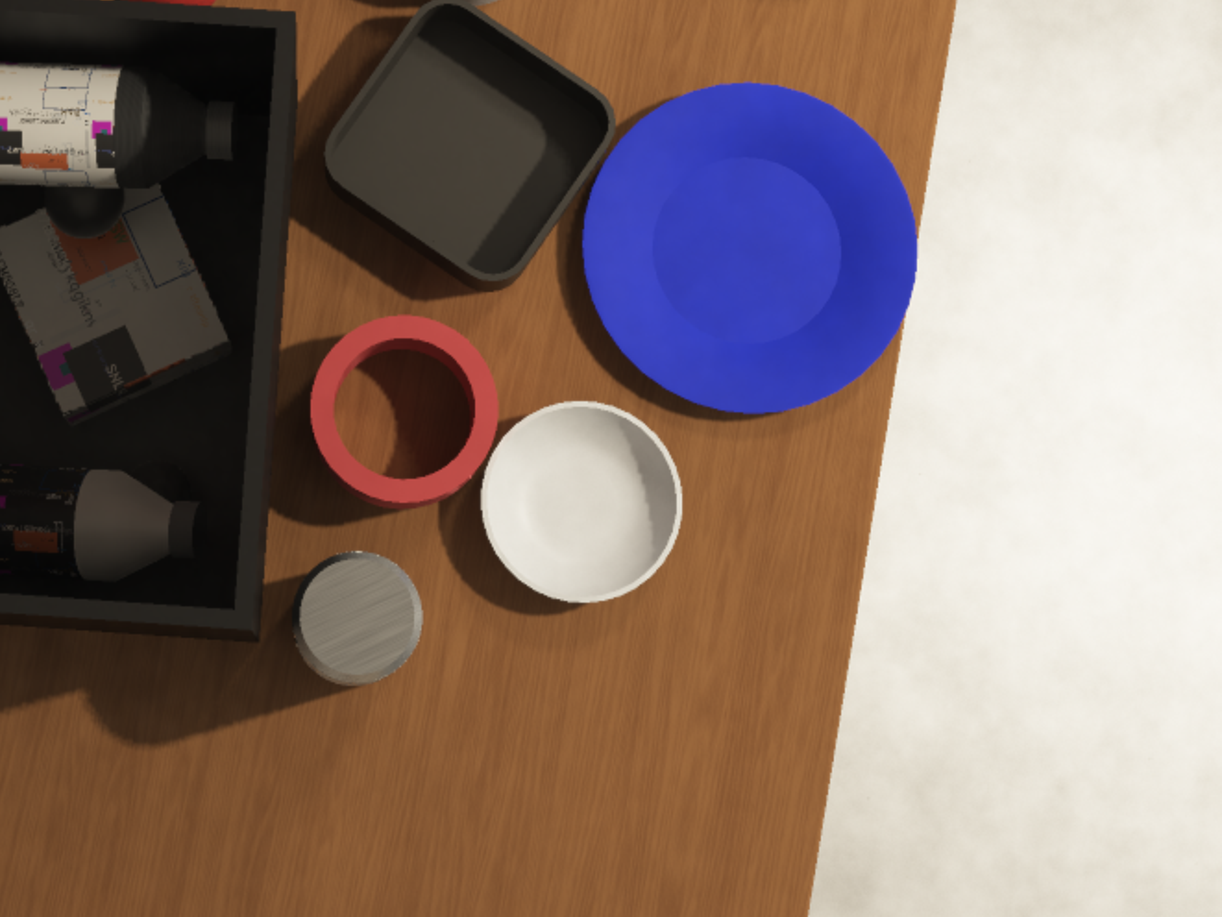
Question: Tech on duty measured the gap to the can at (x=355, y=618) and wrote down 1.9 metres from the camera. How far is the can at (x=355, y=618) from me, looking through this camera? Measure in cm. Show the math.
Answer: Depth = 190.0 cm, as given
Answer: 190.0 cm
